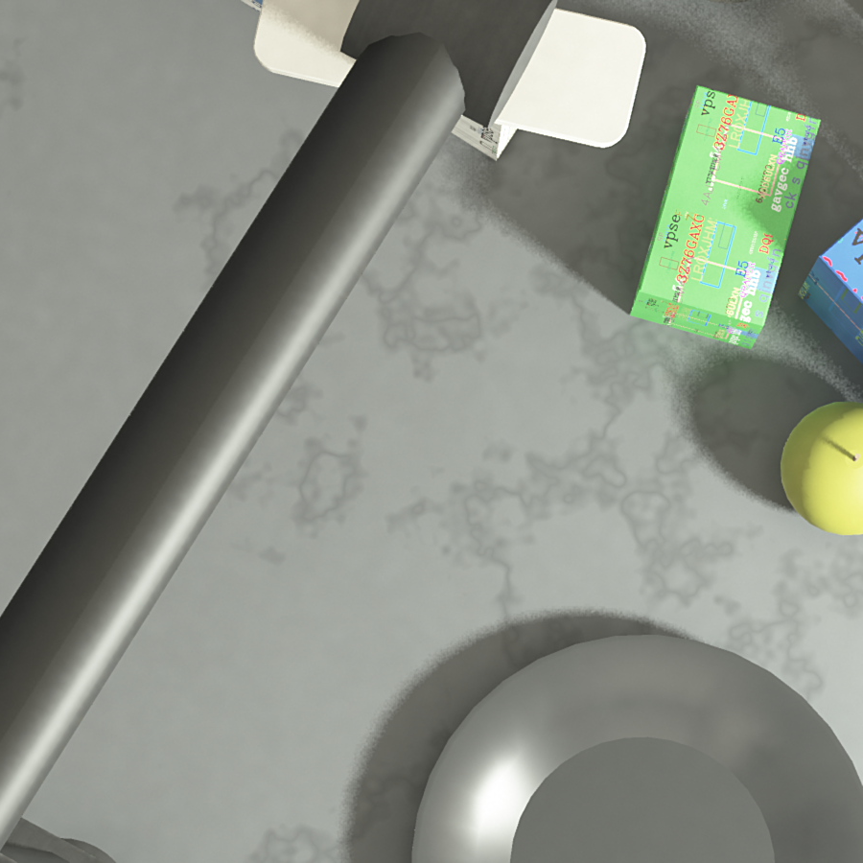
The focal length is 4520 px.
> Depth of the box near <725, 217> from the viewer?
2.1 metres
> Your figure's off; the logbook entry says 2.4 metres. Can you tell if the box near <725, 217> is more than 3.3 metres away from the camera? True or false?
false
